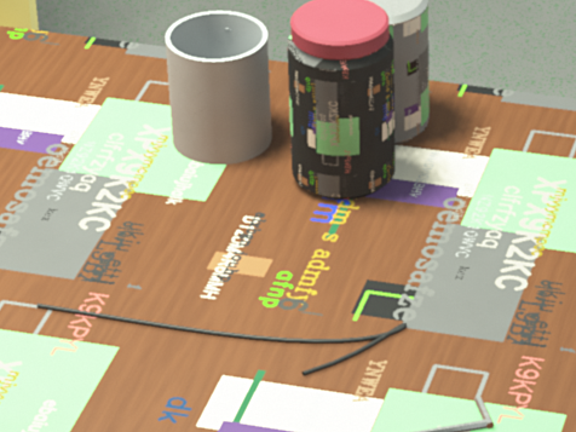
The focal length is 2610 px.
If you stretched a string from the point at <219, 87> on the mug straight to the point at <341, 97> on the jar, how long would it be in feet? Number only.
0.4
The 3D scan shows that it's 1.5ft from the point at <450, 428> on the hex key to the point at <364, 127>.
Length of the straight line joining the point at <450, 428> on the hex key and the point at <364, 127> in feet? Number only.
1.5
